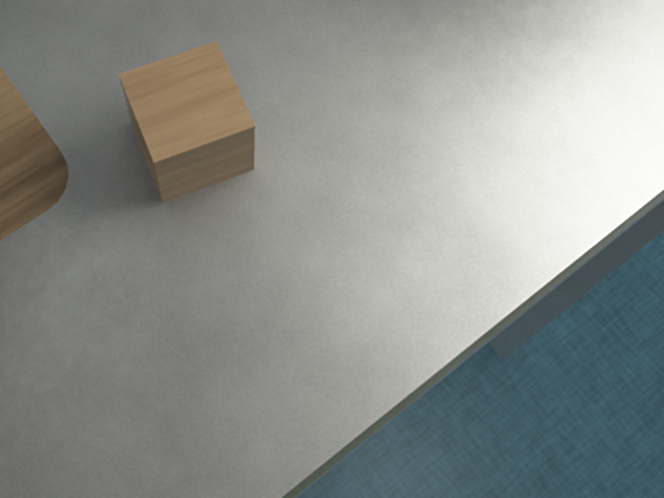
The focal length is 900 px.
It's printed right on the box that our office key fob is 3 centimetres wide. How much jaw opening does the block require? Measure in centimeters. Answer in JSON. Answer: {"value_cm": 3.2}
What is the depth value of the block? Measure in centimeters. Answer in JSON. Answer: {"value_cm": 25.8}
